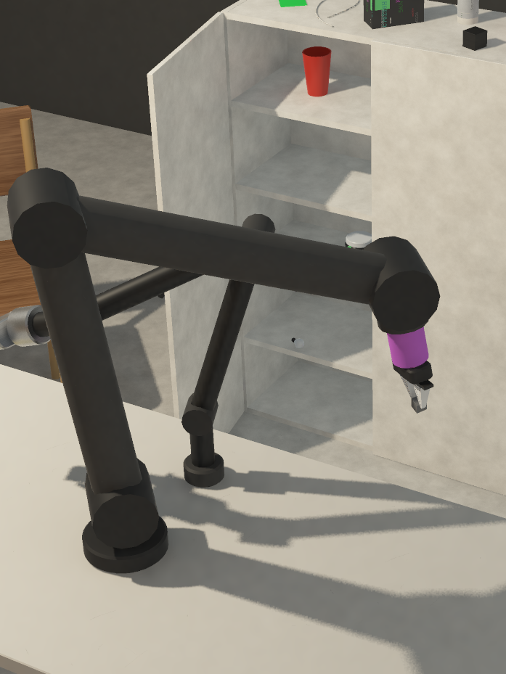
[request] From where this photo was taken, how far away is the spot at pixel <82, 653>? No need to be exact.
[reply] Roughly 8 feet from the viewpoint.
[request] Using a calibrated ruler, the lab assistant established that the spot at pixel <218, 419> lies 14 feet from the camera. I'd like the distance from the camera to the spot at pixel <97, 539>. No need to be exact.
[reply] The depth is 9 feet.
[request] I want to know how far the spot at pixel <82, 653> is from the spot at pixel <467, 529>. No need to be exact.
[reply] 2 feet
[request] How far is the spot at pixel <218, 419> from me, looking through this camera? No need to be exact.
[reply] The depth is 14 feet.
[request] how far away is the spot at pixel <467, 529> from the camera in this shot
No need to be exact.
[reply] 9 feet.
